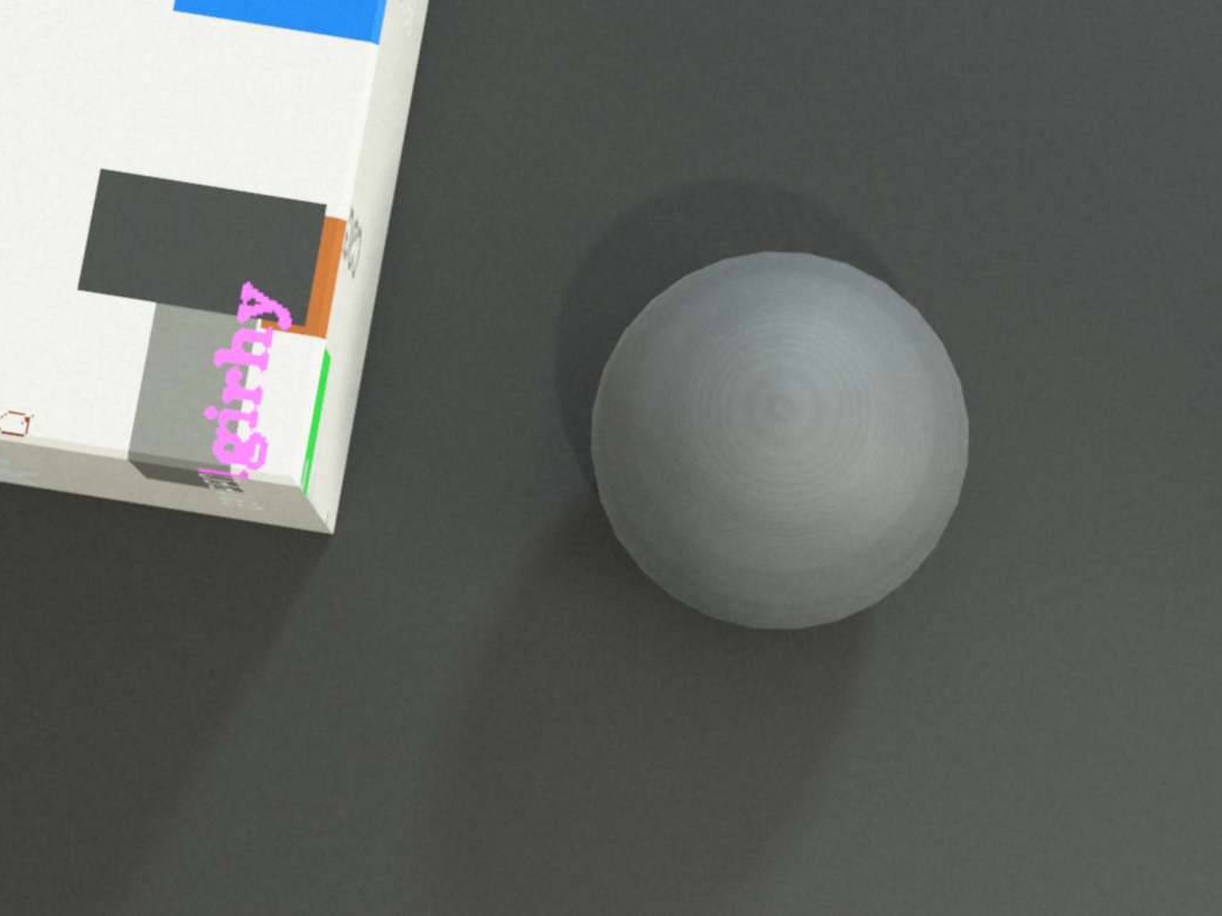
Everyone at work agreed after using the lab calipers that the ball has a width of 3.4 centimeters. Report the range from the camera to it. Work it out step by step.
Physical size = 3.4 cm (given)
Edge pixels: (613, 354), (945, 526)
Size in pixels = √((945 − 613)² + (526 − 354)²) = 374 px
Focal length ≈ 3560 px
Depth = focal length × physical size ÷ size in pixels = 3560 × 3.4 ÷ 374 = 32.4 cm
